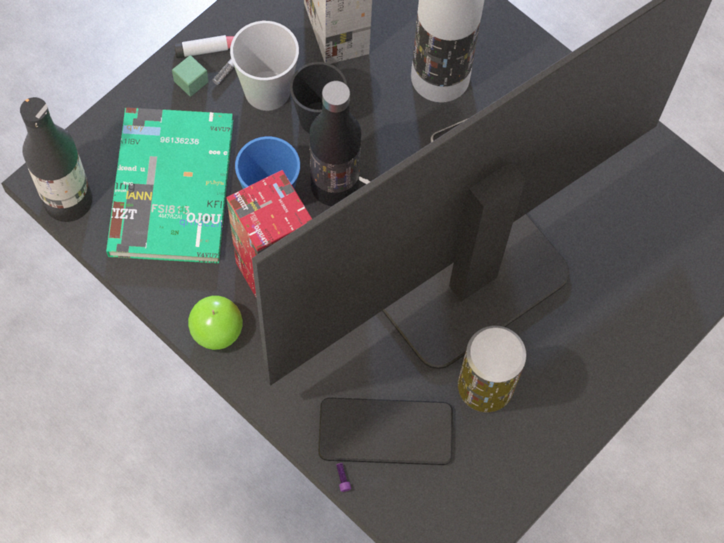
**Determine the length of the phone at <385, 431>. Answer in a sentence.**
The longest visible dimension of the phone at <385, 431> is 15 centimetres.

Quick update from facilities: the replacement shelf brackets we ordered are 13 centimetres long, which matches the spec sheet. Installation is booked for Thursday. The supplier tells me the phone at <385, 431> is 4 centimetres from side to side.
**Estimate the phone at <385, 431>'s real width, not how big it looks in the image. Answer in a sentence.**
The span of the phone at <385, 431> from edge to edge is 4 centimetres.

